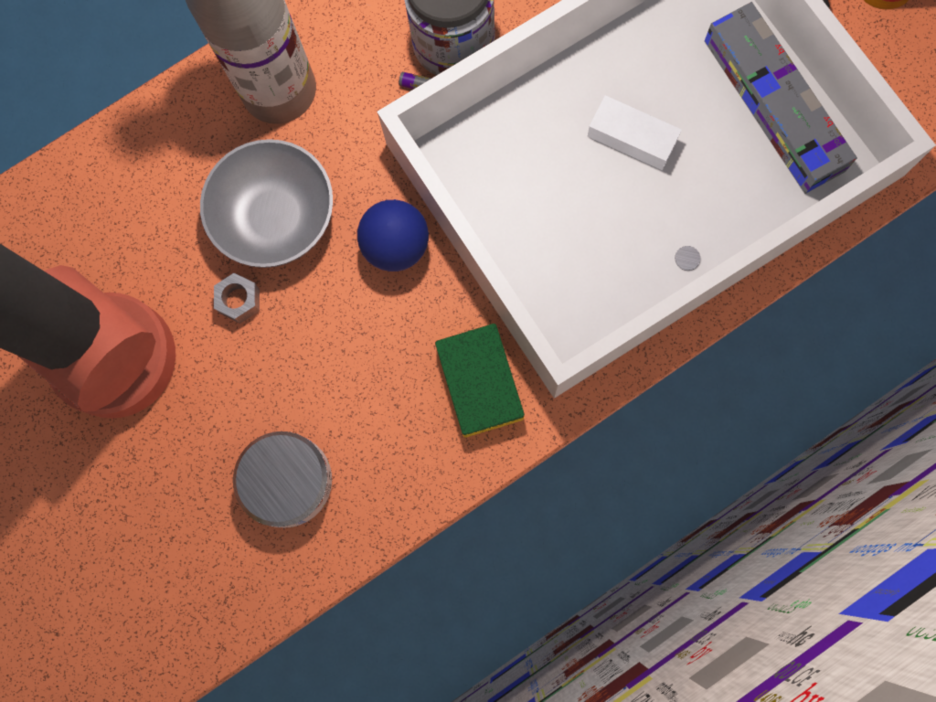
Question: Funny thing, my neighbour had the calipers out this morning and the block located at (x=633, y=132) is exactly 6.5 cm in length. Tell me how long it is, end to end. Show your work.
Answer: Real size = 6.5 cm (your figure)
There's nothing to calculate: the length is 6.5 cm.
